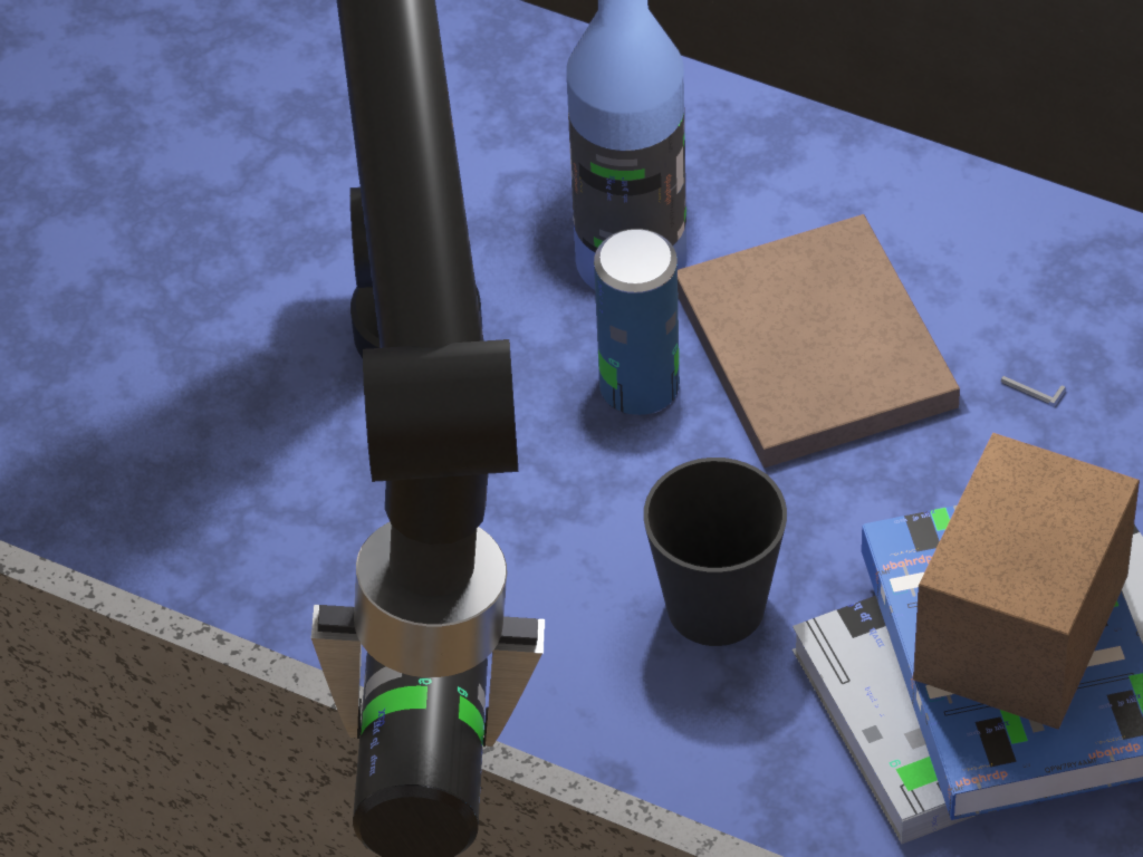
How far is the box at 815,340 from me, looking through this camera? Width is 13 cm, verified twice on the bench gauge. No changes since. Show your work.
Actual size = 13.0 cm (as stated)
Edges: (715, 370), (915, 308)
Size in the image = √((915 - 715)² + (370 - 308)²) = 209 px
Focal length ≈ 4110 px
Distance = focal length · actual size / size in the image = 4110 · 13.0 / 209 = 255.6 cm
